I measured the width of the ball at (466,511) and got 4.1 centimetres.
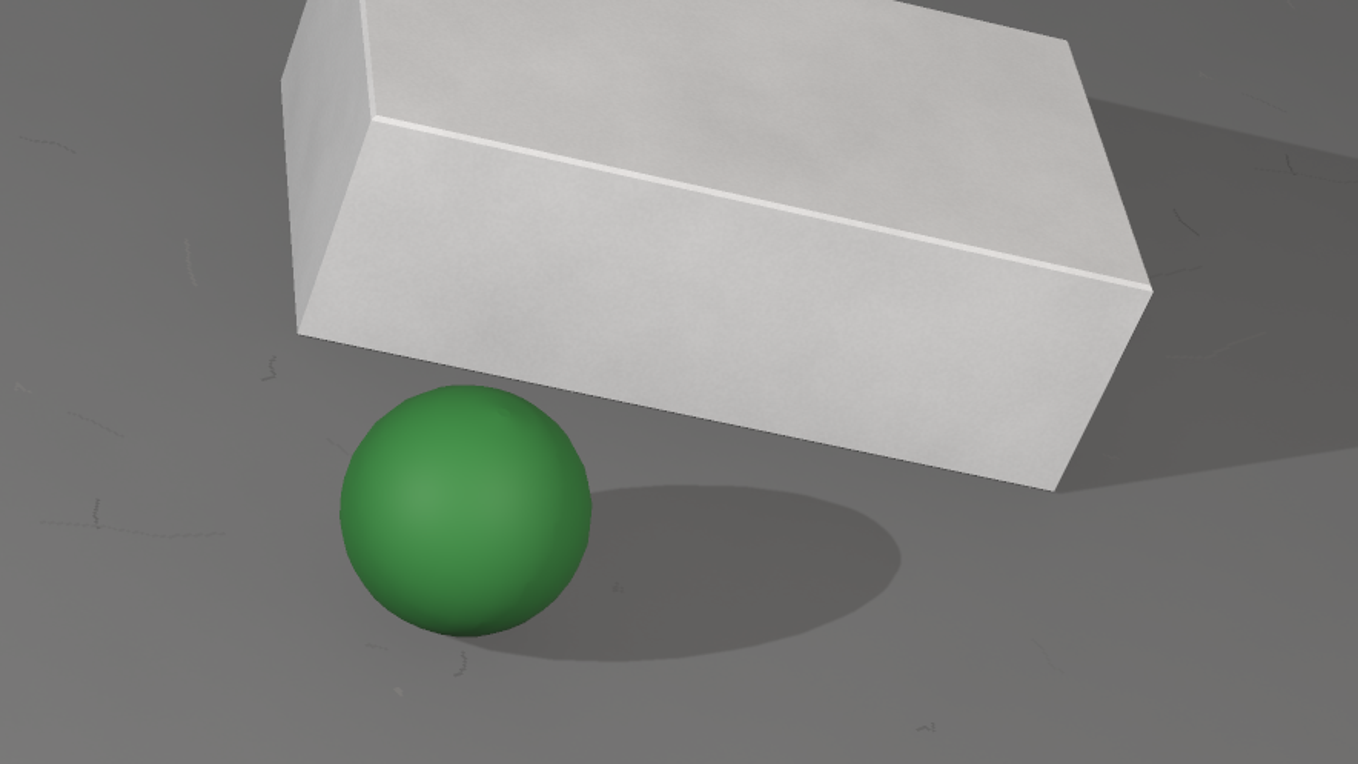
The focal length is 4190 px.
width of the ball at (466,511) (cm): 4.1
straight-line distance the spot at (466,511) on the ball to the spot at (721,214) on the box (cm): 10.3
